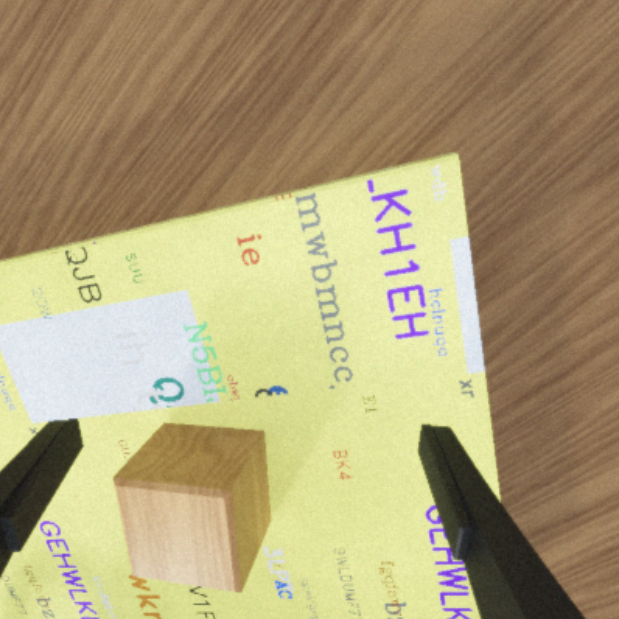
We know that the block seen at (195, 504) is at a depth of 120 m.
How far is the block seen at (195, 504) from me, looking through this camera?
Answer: About 120 mm, going by the photo. Is 120 m a typo?
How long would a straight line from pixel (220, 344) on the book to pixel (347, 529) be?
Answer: They're about 66 mm apart.
